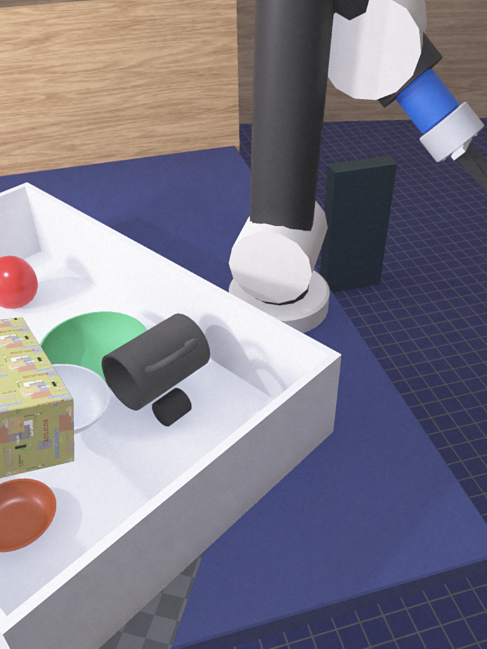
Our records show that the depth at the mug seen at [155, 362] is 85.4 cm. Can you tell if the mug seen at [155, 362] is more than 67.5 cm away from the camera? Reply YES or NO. YES
